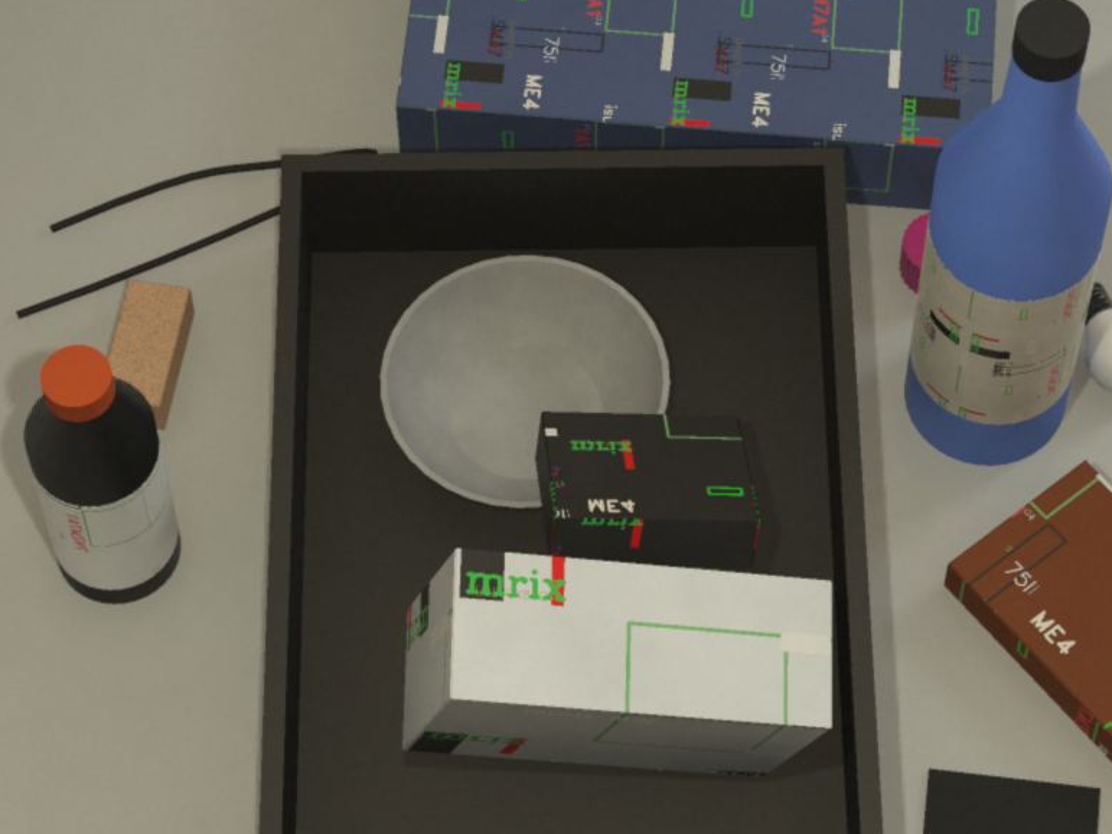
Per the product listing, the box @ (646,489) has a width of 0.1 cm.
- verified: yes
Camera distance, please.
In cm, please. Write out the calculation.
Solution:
0.1 cm can't be right, so I'll go by the picture.
Real size ≈ 9.3 cm
Edges: (540, 487), (754, 492)
Size in pixels = √((754 - 540)² + (492 - 487)²) = 214 px
Focal length ≈ 3680 px
Depth = focal length · real size / size in pixels = 3680 · 9.3 / 214 = 159.9 cm
